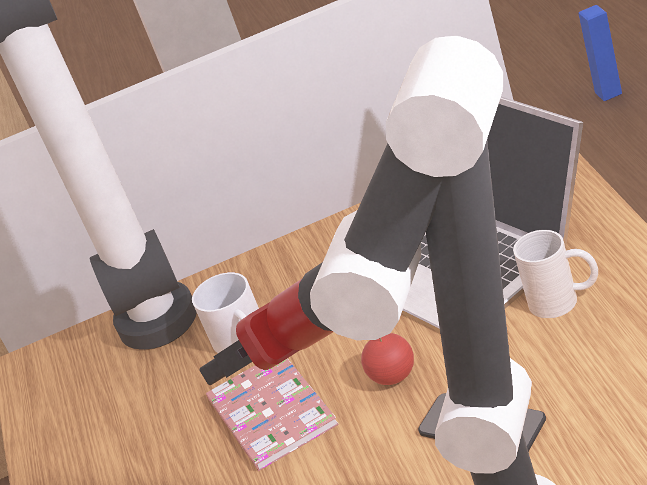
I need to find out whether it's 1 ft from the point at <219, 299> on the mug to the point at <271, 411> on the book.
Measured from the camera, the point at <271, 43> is 7.3 ft away.
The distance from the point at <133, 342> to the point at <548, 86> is 6.4 ft.
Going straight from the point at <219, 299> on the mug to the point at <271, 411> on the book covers 0.8 ft.
